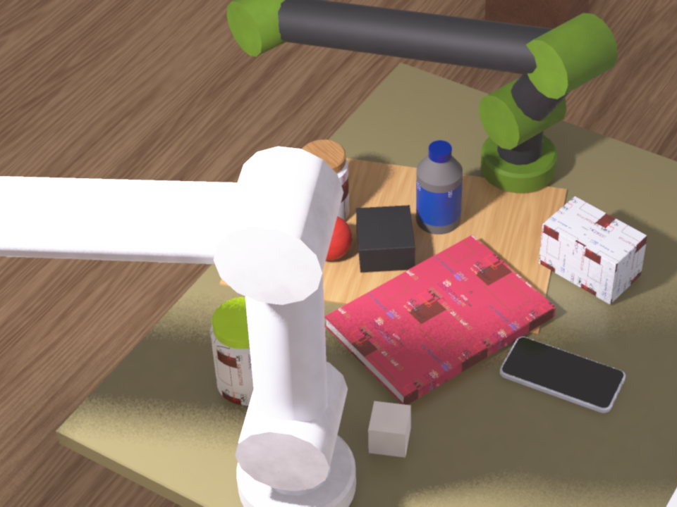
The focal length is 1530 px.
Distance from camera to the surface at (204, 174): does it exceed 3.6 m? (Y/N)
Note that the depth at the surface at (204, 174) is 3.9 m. Y
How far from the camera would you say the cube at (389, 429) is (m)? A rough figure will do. 2.1
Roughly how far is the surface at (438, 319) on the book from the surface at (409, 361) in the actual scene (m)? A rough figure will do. 0.1
